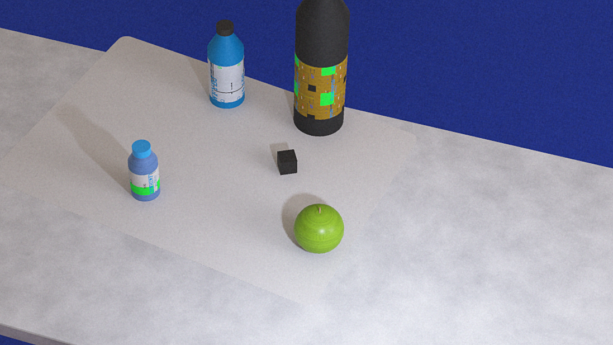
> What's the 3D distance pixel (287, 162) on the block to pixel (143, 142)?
0.24 m
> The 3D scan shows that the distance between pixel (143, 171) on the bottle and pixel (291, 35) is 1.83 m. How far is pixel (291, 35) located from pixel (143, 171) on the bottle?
1.83 m
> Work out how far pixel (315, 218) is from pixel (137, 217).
0.3 m
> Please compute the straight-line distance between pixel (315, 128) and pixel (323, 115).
0.03 m
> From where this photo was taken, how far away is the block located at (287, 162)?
1.97 m
